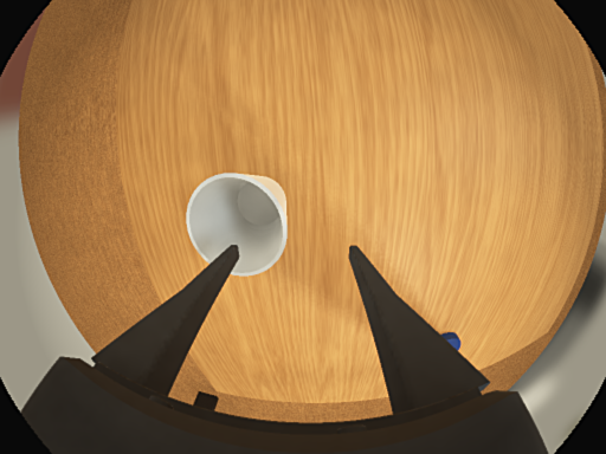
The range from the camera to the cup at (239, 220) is 21.8 cm.
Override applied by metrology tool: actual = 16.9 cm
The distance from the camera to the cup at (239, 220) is 16.9 cm.
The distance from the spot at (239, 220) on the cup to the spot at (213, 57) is 15 cm.
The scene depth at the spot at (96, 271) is 96.9 cm.
